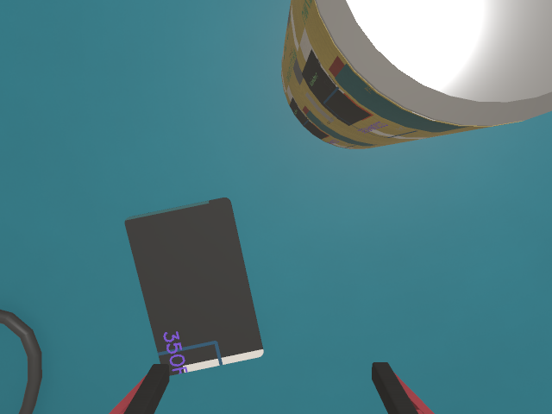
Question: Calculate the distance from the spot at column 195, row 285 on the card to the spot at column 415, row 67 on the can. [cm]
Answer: approximately 15cm

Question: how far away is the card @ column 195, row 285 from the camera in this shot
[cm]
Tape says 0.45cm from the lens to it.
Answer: I think there's been a mix-up: it looks like 18.4cm, not 0.45cm.

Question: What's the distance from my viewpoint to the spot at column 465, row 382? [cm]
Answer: approximately 19.6cm

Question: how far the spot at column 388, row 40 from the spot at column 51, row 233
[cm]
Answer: approximately 18cm

